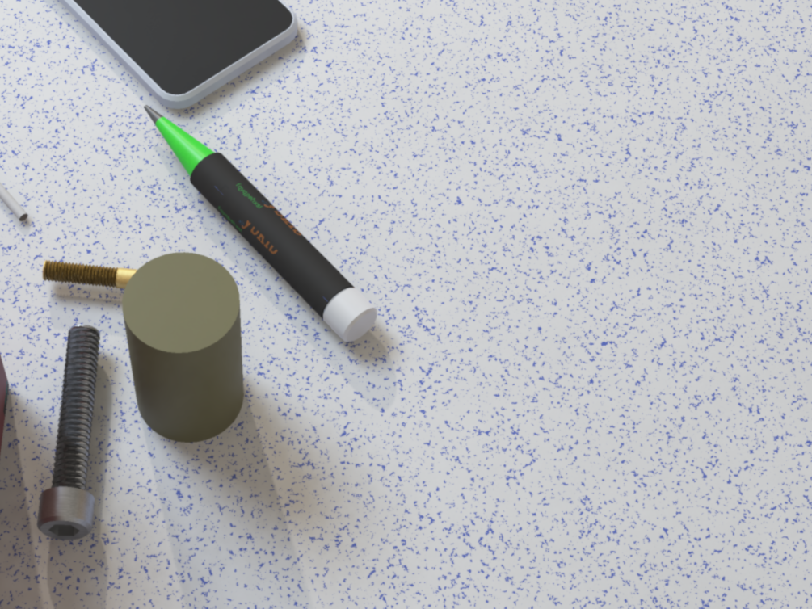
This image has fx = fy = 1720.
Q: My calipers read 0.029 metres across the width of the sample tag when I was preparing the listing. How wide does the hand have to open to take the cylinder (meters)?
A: 0.037
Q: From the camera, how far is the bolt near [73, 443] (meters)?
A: 0.592
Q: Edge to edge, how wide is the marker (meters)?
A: 0.016
